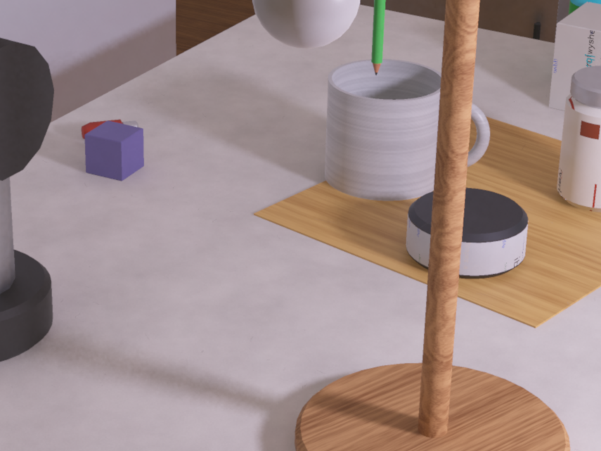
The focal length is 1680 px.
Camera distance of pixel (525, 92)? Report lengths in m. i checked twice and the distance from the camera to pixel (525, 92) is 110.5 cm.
1.105 meters
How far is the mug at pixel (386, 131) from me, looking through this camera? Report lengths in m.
0.926 meters
